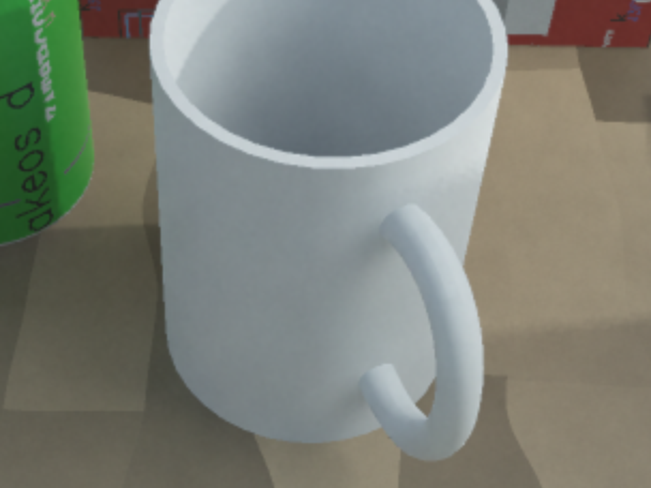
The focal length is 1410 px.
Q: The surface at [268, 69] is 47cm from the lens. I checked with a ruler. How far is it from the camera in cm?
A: 47 cm
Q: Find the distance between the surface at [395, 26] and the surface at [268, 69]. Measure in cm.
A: 4.6 cm
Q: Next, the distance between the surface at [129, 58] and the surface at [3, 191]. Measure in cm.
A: 11.6 cm
